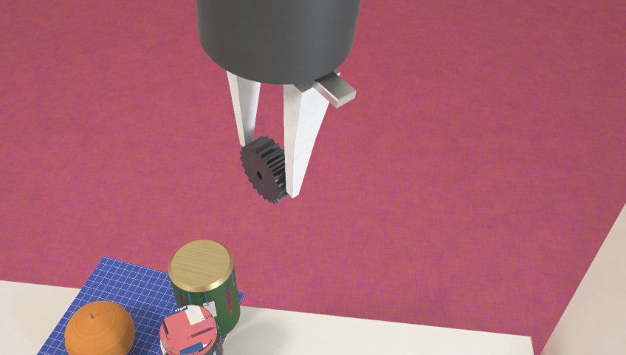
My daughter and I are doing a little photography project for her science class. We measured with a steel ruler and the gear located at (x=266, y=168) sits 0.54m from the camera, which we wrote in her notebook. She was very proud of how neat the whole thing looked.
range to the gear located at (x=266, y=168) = 0.54m
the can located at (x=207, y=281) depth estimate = 0.883m
